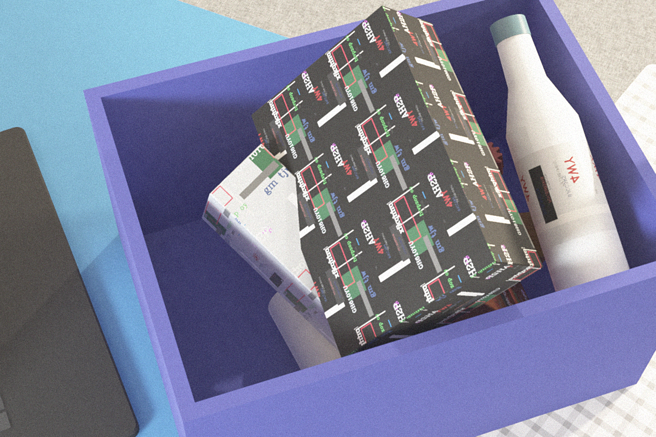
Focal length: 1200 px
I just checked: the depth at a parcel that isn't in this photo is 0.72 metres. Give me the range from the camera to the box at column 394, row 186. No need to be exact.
The box at column 394, row 186 sits about 0.86 metres away.
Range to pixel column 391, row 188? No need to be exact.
Looks like 0.86 metres.
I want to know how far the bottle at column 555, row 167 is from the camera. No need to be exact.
Roughly 0.93 metres.
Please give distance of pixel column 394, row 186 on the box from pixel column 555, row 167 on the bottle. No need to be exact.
Straight line: 0.15 metres.
